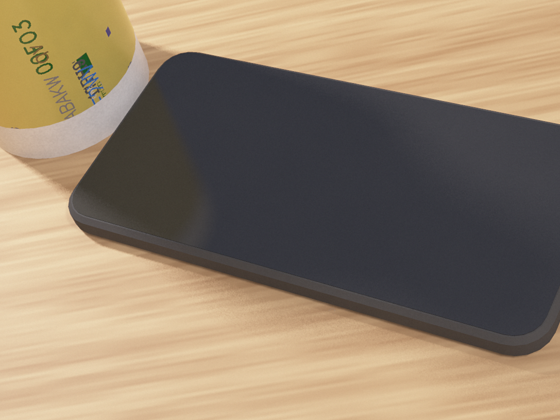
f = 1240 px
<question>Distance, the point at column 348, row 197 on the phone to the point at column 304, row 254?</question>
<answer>The 3D distance between the point at column 348, row 197 on the phone and the point at column 304, row 254 comes to 0.9 inches.</answer>
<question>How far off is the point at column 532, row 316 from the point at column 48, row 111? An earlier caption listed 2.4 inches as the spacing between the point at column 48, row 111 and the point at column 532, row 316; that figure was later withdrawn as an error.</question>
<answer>The straight-line distance between the point at column 48, row 111 and the point at column 532, row 316 is 6.6 inches.</answer>
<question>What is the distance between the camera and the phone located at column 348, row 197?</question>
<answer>Along the camera's viewing axis, the phone located at column 348, row 197 is 14.1 inches out.</answer>
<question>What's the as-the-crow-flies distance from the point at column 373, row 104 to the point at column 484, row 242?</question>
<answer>The direct distance between the point at column 373, row 104 and the point at column 484, row 242 works out to 2.5 inches.</answer>
